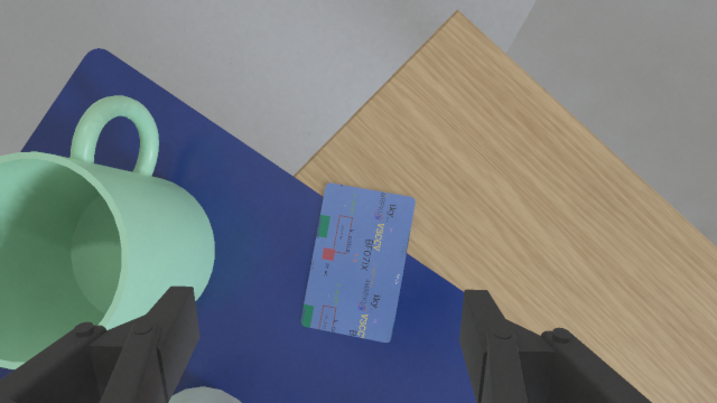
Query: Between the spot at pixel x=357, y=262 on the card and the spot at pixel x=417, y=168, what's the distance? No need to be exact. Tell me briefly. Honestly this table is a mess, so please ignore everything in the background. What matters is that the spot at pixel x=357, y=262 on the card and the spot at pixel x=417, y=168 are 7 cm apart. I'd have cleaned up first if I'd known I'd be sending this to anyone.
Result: 7 cm
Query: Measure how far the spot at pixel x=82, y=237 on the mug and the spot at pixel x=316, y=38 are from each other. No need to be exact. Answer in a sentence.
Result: I get 98 cm.
